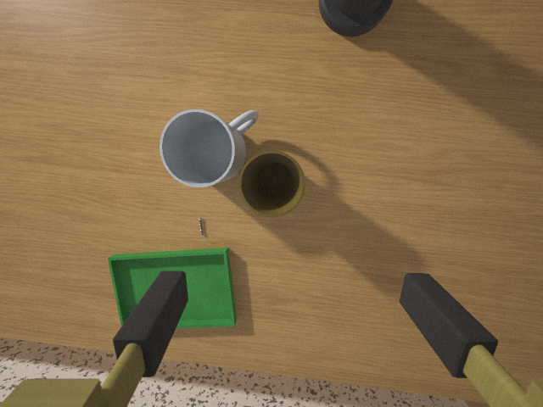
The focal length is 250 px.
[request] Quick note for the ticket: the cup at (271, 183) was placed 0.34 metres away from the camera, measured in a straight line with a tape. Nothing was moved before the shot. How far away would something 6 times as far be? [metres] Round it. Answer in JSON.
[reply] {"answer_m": 2.04}
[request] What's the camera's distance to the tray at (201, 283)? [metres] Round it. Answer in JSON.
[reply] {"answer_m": 0.37}
